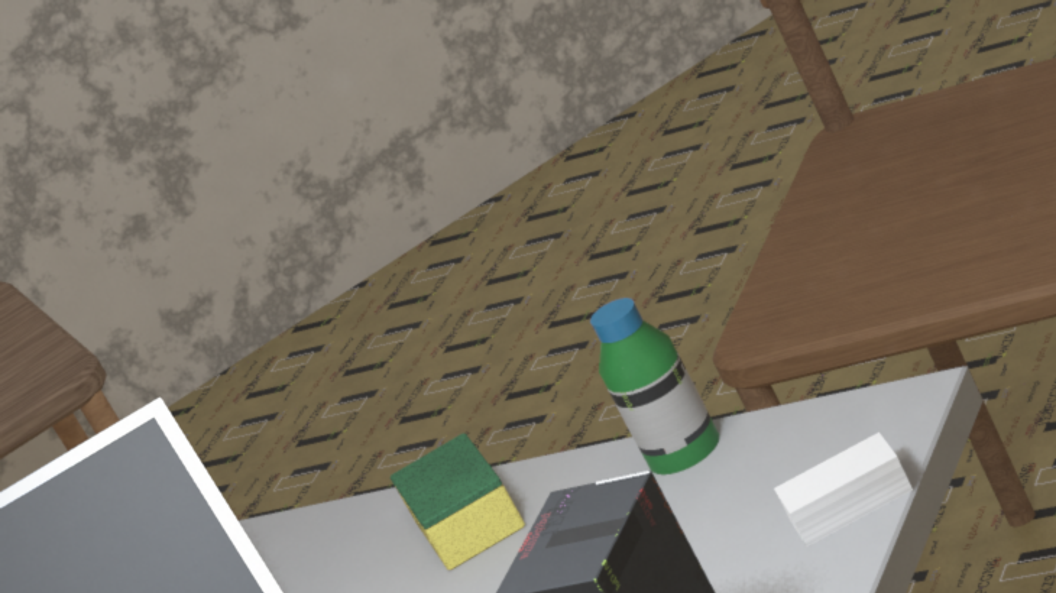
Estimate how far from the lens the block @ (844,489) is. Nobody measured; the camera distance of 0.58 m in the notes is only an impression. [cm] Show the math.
Real size ≈ 4.0 cm
Opposite edges: (828, 461), (859, 518)
Size in the image = √((859 - 828)² + (518 - 461)²) = 65 px
Focal length ≈ 3230 px
Depth = focal length · real size / size in the image = 3230 · 4.0 / 65 = 198.8 cm
